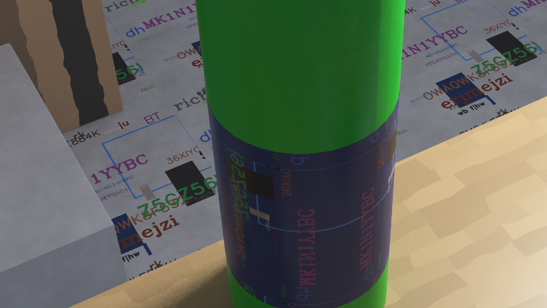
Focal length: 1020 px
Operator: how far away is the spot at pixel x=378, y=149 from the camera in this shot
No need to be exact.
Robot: Its depth is about 45cm.
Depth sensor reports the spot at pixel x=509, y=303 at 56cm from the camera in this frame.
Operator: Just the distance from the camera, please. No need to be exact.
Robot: 56cm from the camera.
